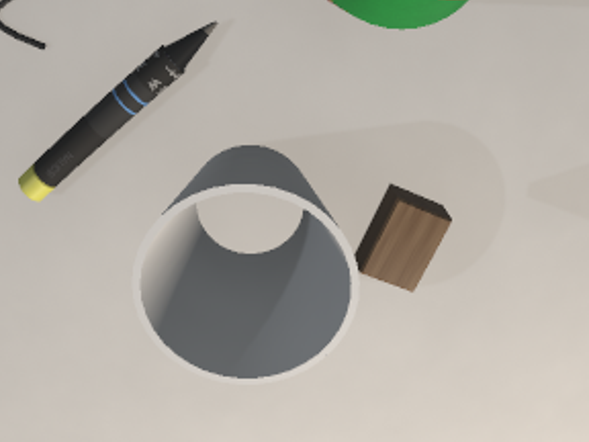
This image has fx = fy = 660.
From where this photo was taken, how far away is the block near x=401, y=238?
30.4cm
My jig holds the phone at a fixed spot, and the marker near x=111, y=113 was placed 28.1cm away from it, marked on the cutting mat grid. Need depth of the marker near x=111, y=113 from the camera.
28.1cm
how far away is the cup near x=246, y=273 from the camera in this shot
30.8cm
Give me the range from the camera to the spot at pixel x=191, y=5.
28cm
